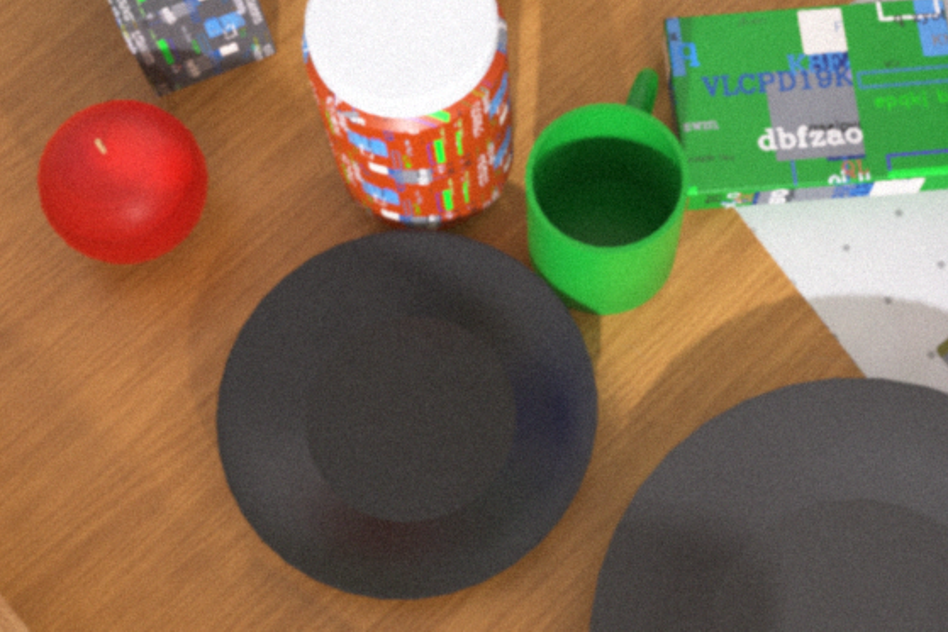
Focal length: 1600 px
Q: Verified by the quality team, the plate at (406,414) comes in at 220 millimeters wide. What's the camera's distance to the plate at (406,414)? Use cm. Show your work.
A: Actual size: about 22.0 cm (from the question)
Edges: (216, 415), (596, 415)
Size in pixels = 596 - 216 = 380 px
Depth = focal length * actual size / size in pixels = 1600 * 22.0 / 380 = 92.6 cm
